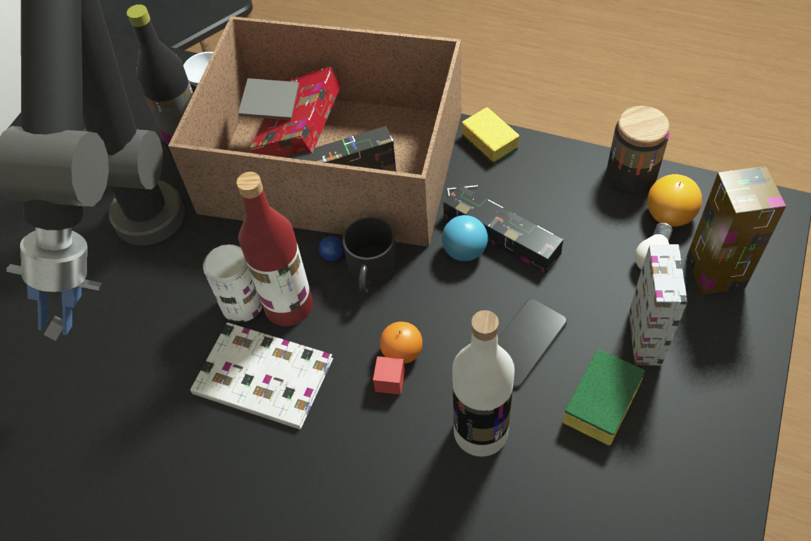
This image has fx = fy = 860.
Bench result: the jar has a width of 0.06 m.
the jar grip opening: 0.06 m.
